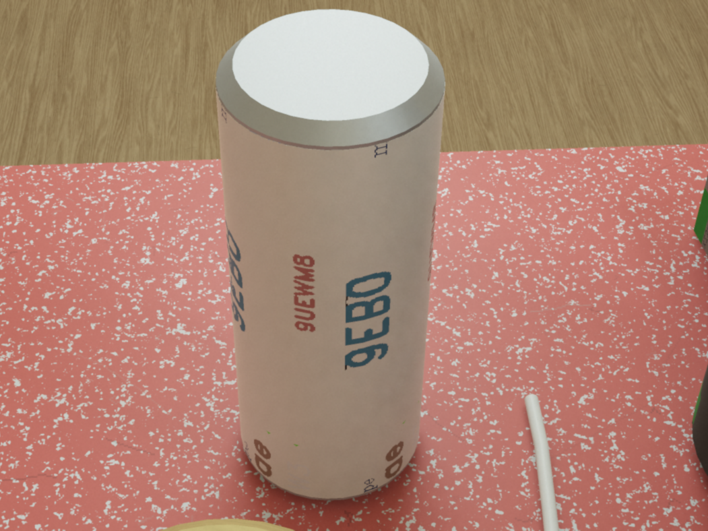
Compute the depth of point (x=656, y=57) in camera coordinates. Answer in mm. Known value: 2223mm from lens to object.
2223
